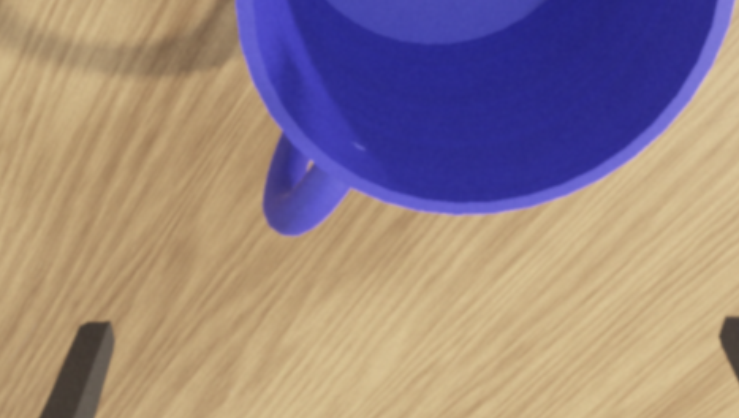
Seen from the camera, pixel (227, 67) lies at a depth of 0.236 metres.
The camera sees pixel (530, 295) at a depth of 0.292 metres.
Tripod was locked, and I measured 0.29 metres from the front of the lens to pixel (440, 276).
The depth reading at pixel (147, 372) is 0.315 metres.
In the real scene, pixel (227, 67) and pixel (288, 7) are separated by 0.057 metres, point to point.
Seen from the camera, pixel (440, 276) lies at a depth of 0.29 metres.
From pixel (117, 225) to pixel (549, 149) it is 0.156 metres.
